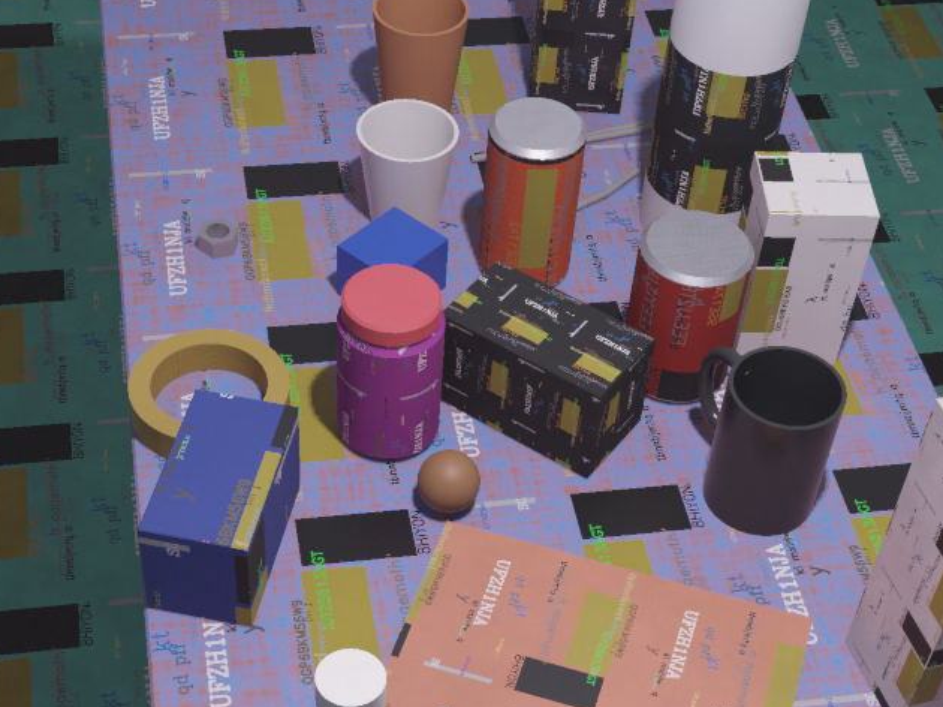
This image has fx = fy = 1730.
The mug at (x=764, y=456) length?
11.8 cm

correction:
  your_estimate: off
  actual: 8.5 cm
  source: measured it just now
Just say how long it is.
8.5 cm

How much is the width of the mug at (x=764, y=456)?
5.3 cm

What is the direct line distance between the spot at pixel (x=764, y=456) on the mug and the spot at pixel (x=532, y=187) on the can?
18.4 cm

